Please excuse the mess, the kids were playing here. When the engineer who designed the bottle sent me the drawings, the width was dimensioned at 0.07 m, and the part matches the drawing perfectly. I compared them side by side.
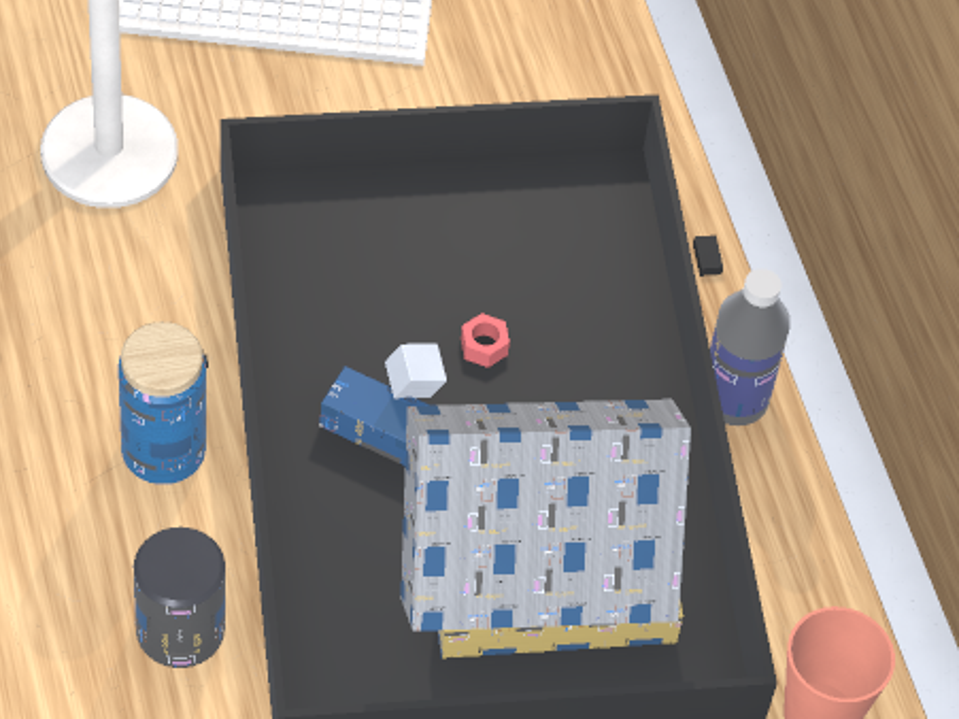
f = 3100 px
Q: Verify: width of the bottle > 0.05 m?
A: yes
